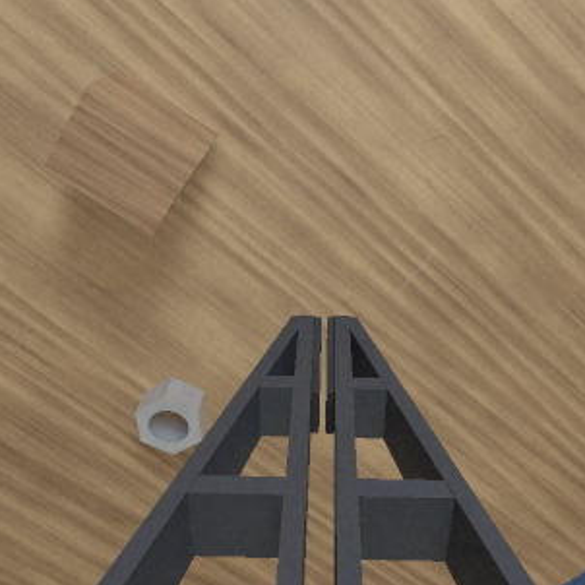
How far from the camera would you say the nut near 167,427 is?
27.5 cm

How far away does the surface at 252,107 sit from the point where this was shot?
20.6 cm

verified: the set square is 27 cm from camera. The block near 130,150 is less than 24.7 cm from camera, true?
Yes

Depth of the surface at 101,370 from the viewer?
26.9 cm

